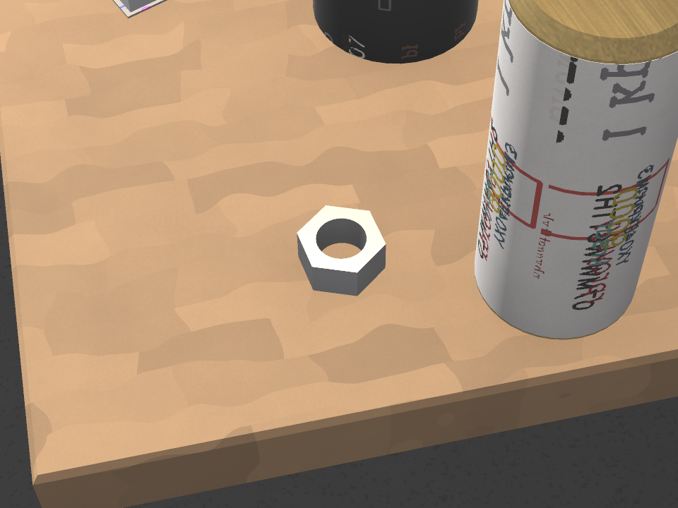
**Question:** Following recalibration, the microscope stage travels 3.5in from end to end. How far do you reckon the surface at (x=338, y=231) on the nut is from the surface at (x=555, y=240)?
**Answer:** 3.5in

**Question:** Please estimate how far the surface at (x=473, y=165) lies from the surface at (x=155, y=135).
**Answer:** 4.5in

